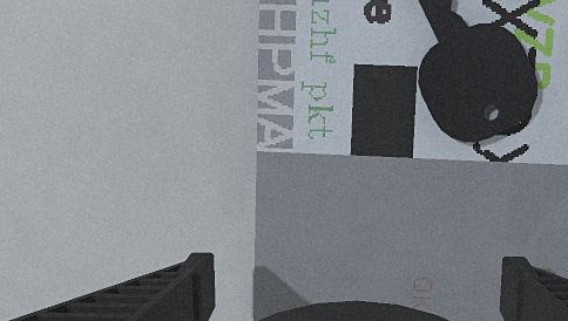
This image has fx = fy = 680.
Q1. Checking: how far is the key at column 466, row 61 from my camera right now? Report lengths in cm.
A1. 16.6

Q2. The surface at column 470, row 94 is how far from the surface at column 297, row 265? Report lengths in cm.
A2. 6.4

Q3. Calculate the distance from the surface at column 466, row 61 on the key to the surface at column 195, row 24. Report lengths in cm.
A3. 7.1

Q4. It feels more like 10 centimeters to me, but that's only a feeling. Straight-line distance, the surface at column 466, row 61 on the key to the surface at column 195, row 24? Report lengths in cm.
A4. 7.1

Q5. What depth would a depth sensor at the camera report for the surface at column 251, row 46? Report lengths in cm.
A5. 17.9

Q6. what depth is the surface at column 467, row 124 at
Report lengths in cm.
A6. 16.8

